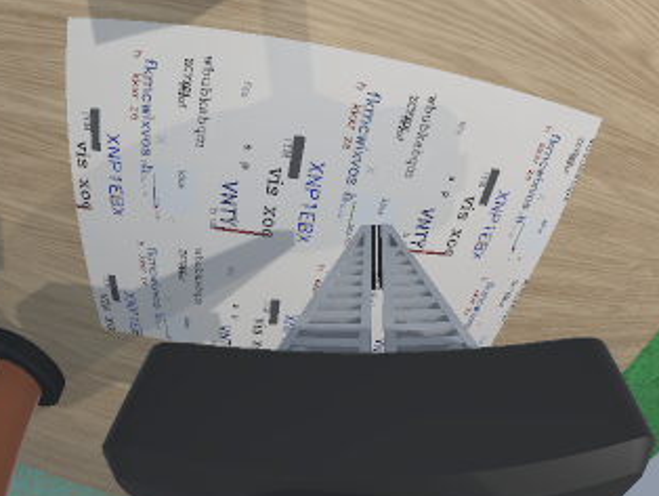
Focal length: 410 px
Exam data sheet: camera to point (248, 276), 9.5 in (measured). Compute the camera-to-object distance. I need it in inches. 9.5 in.
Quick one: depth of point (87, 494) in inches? 18.9 in.
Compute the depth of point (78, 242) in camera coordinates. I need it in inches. 8.7 in.
